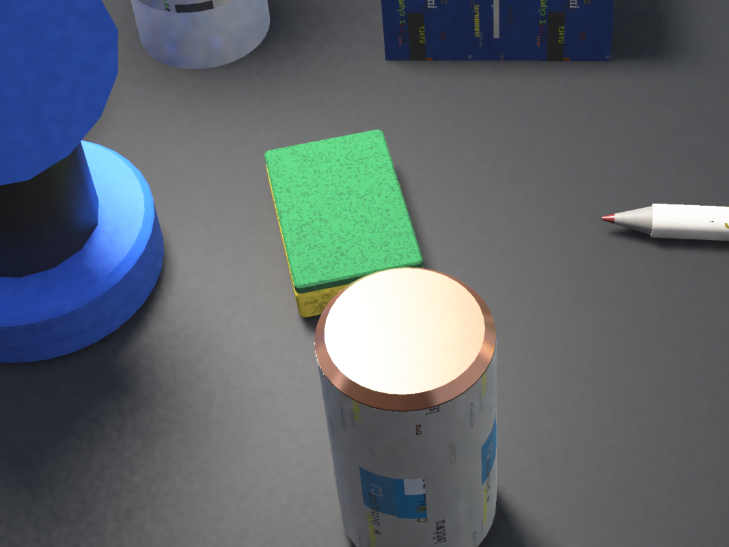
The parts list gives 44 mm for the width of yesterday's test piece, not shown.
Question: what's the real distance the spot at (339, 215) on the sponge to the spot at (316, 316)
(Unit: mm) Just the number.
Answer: 51

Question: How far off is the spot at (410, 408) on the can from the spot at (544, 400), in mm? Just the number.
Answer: 157

